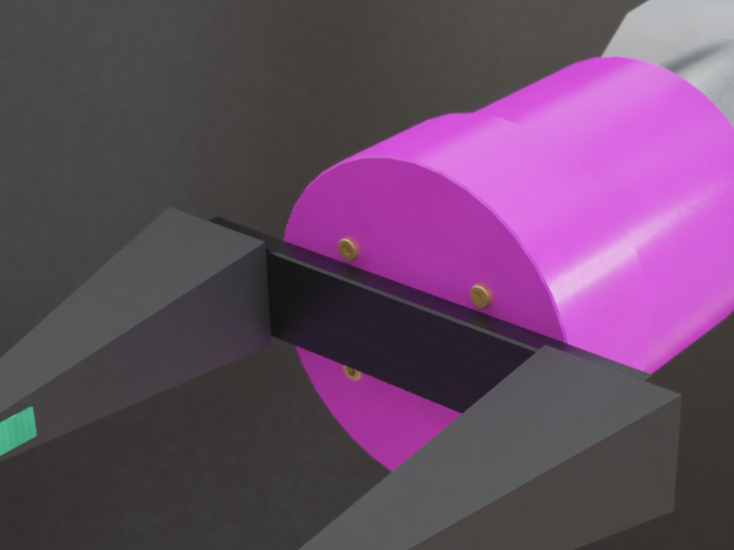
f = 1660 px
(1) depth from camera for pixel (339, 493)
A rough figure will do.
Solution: About 64 centimeters
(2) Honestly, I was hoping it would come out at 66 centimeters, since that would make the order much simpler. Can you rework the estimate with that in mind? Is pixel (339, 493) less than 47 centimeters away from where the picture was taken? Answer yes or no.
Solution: No
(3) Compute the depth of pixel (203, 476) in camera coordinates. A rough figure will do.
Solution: About 61 centimeters
